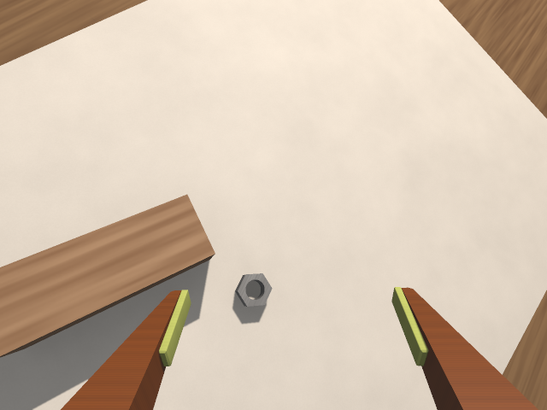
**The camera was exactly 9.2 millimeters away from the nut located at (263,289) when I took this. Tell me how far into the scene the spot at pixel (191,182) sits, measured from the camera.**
217 millimeters

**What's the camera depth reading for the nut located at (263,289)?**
That 9.2 millimeters doesn't fit this picture. I'd estimate 204 millimeters.

